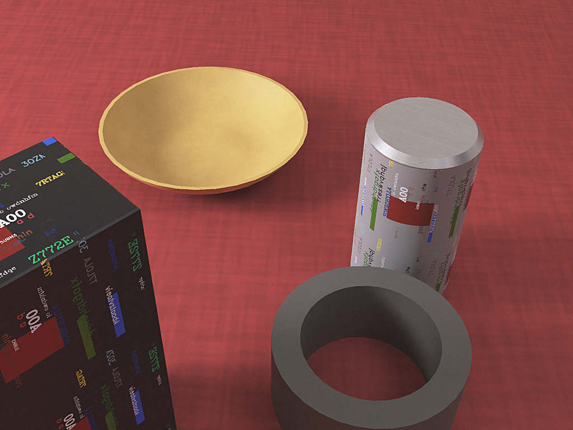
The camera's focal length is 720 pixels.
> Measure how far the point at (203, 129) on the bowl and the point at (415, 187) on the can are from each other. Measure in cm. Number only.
25.3
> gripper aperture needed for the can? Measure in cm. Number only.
6.4
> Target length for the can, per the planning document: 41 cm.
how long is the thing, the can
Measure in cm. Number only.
10.4
